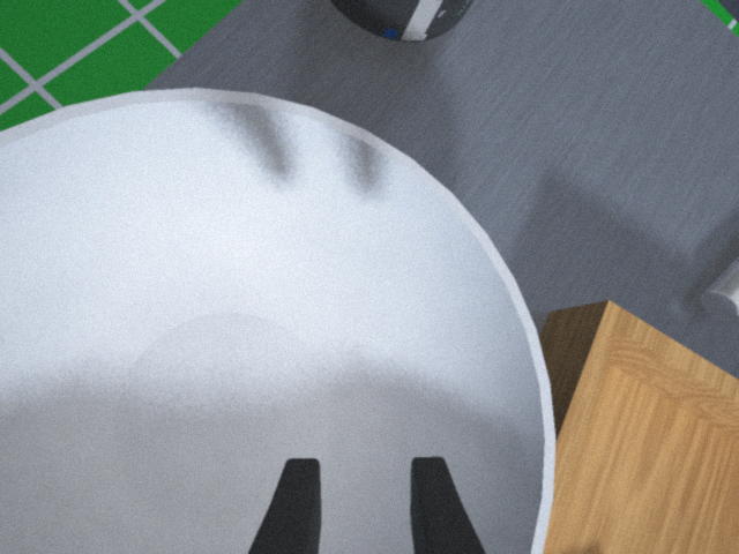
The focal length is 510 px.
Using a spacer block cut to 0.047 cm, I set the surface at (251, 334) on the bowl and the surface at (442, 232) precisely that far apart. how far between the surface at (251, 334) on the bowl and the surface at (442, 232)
That 0.047 cm doesn't fit this picture. I'd estimate 6.8 cm.
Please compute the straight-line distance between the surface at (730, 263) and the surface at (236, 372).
20.8 cm
